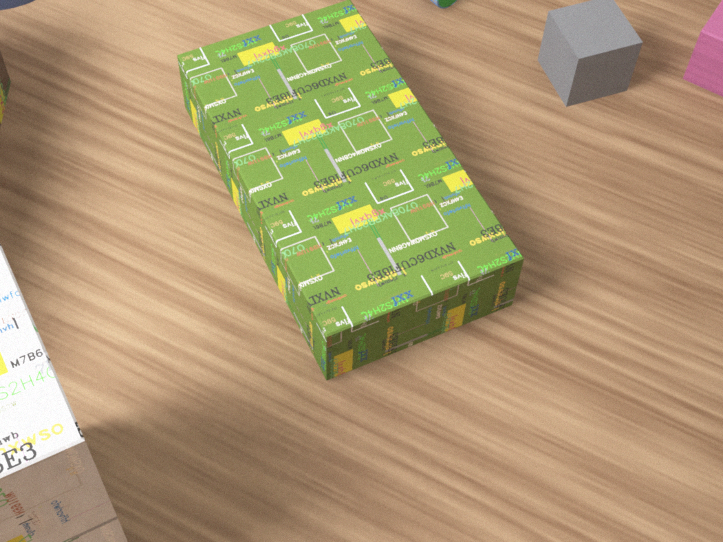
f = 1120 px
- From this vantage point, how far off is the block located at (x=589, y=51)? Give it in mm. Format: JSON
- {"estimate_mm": 537}
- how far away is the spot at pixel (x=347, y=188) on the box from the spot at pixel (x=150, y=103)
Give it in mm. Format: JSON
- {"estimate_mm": 133}
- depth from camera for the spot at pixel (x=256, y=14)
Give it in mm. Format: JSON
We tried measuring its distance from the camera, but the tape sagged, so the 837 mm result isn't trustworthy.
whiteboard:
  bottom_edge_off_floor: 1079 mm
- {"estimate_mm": 593}
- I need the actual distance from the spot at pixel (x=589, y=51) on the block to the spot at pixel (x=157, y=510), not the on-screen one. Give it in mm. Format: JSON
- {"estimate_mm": 290}
